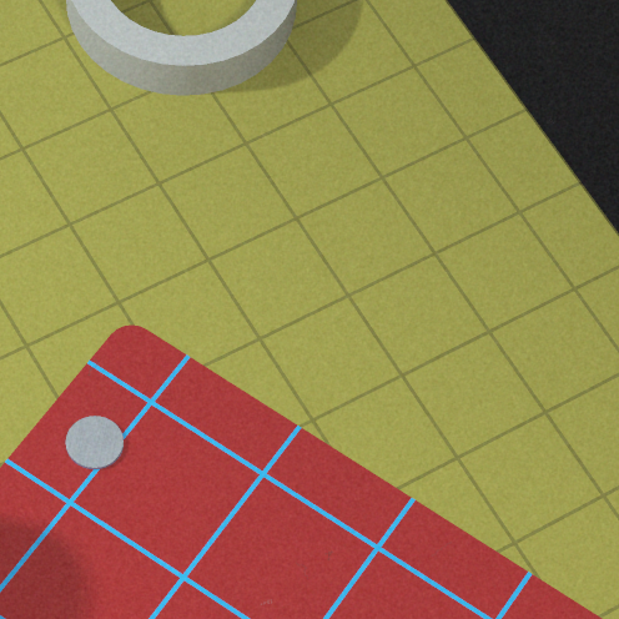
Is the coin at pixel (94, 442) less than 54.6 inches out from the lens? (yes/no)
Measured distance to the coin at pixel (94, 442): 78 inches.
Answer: No.
